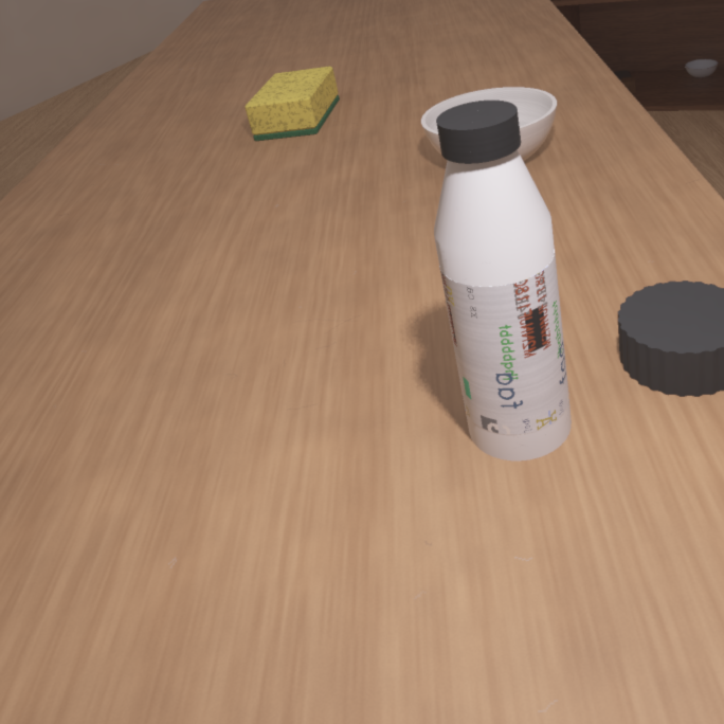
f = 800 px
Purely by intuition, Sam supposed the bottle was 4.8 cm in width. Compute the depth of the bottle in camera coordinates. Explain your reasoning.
Real size ~ 4.4 cm
Edge pixels: (444, 286), (556, 274)
Size in the image = sqrt((556 - 444)**2 + (286 - 274)**2) = 113 px
Distance from the camera = focal length * real size / size in the image = 800 * 4.4 / 113 = 31.2 cm
